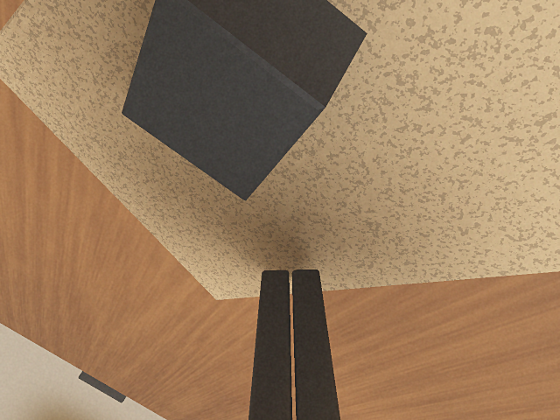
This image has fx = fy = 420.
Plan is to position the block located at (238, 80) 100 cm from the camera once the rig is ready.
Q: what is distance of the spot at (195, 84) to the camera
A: roughly 5.8 cm
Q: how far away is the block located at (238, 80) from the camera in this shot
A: roughly 5.5 cm
